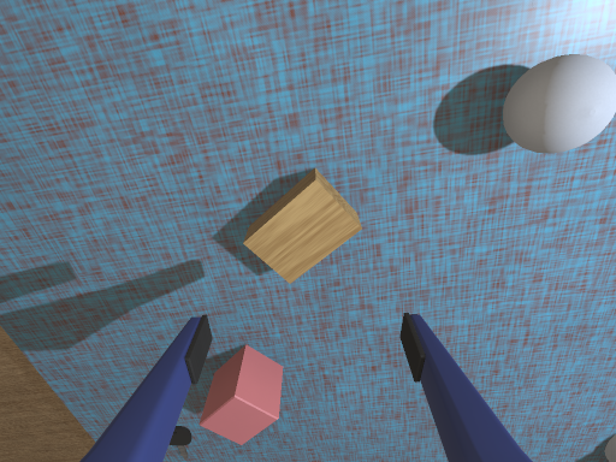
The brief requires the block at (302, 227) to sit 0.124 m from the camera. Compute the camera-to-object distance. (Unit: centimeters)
17.7
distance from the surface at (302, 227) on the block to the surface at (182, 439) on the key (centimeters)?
26.4
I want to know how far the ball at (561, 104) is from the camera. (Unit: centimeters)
13.1
